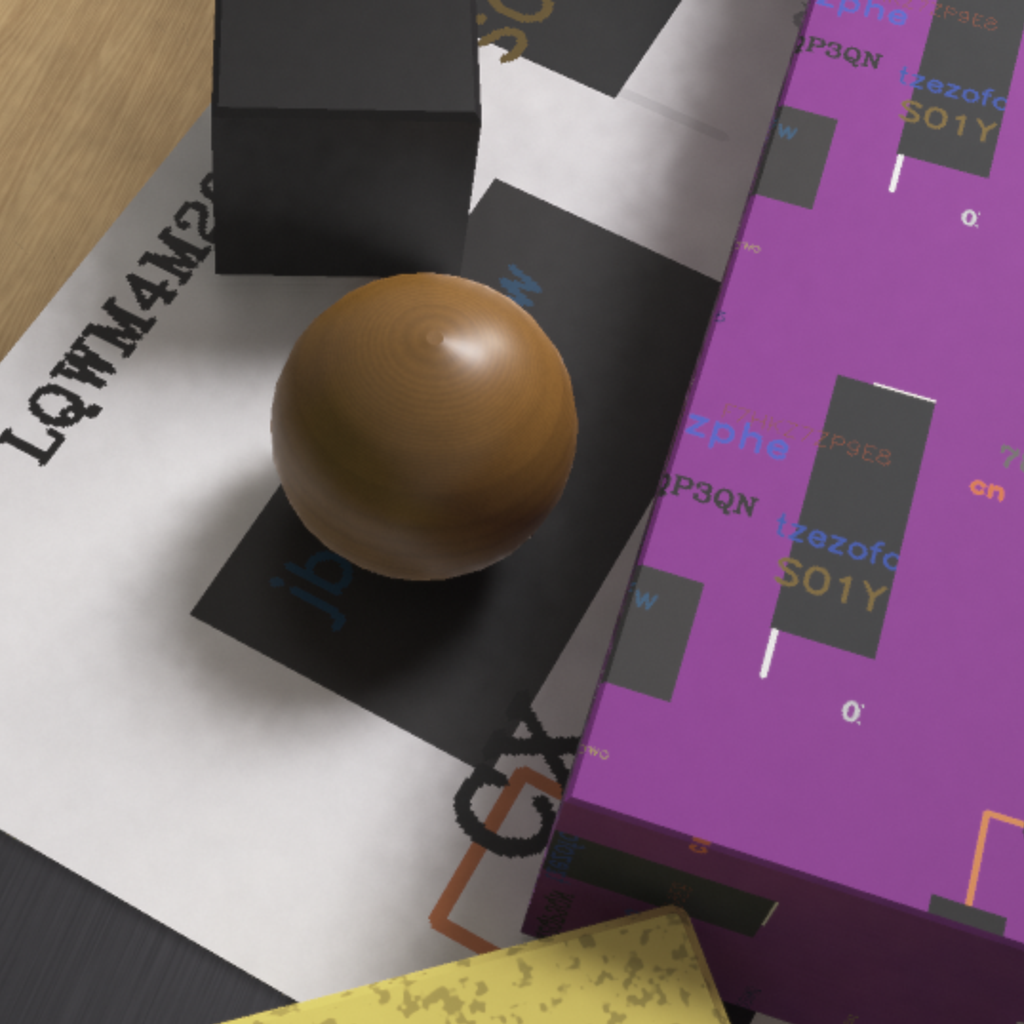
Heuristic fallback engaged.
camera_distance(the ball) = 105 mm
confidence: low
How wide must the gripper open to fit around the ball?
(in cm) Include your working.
Depth ≈ 36.9 cm
Edge pixels: (302, 518), (546, 335)
Size in the image = √((546 − 302)² + (518 − 335)²) = 305 px
Focal length ≈ 2050 px
Physical size = depth × size in the image / focal length = 36.9 × 305 / 2050 = 5.5 cm
